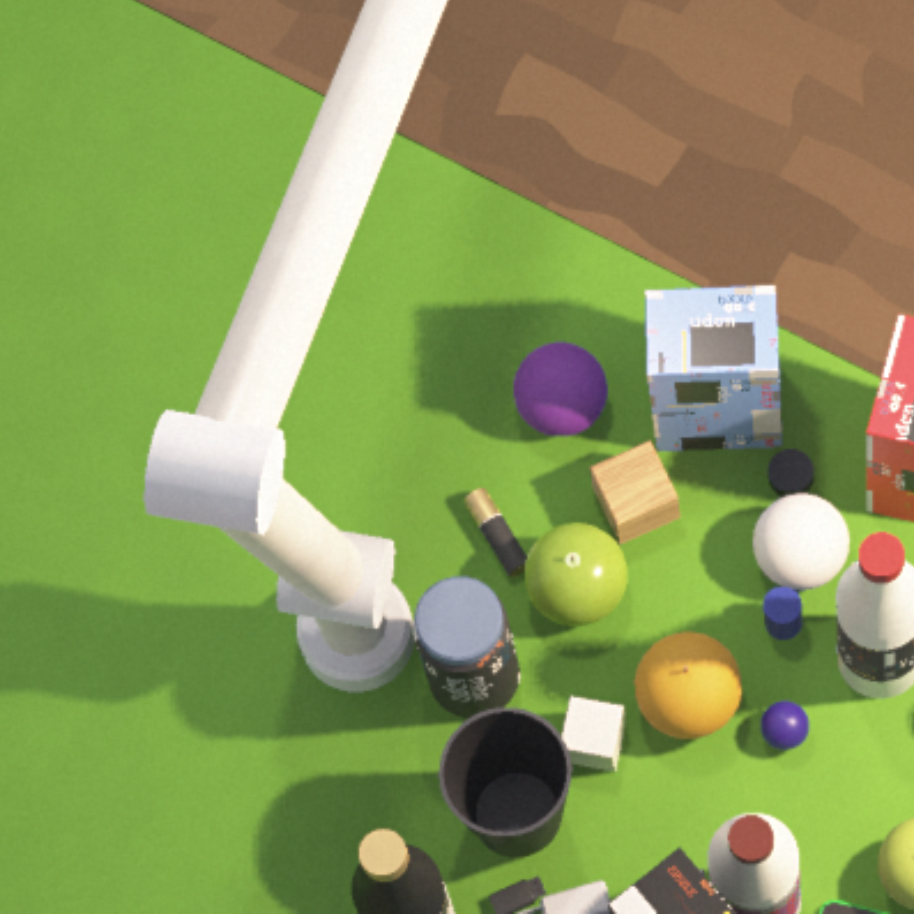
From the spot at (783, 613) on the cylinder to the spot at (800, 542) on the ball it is 0.05 m.
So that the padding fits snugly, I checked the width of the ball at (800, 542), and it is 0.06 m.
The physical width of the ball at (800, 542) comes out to 0.06 m.
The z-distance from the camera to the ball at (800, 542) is 2.96 m.
